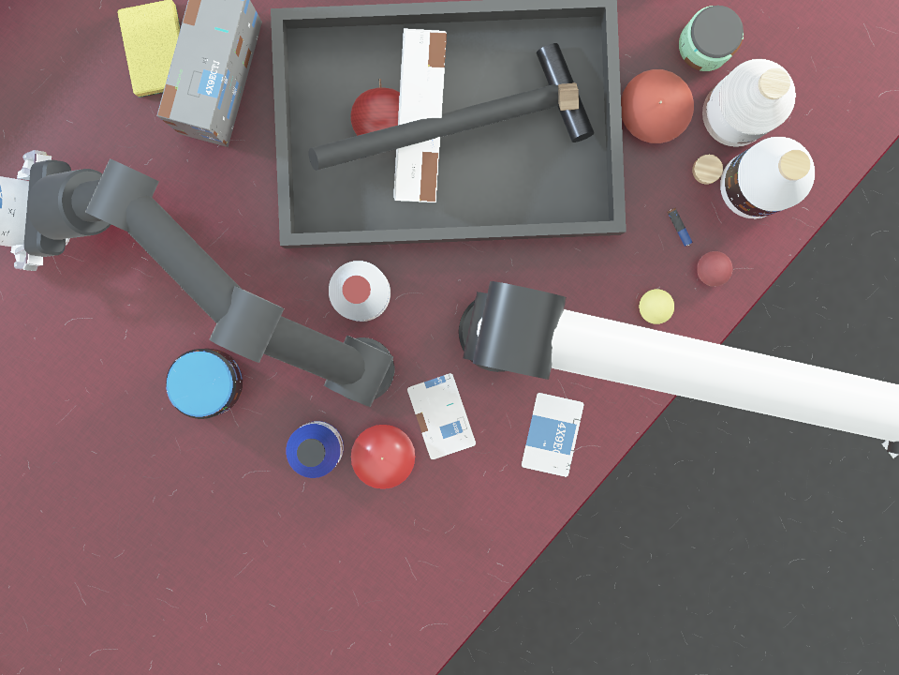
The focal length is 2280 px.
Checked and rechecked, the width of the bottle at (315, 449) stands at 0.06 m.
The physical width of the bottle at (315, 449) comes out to 0.06 m.
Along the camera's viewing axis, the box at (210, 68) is 2.25 m out.
